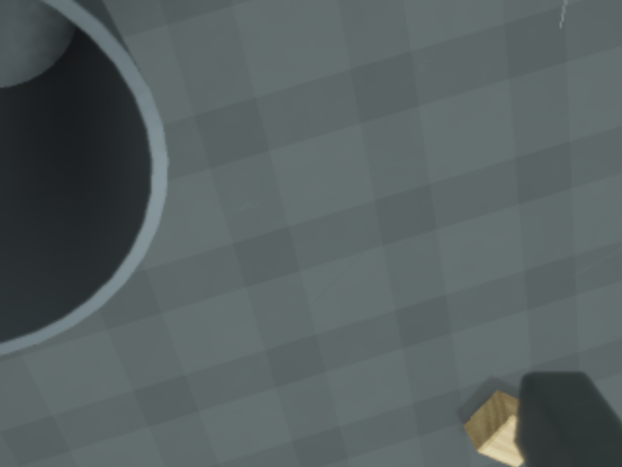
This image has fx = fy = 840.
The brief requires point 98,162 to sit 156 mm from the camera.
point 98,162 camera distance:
201 mm
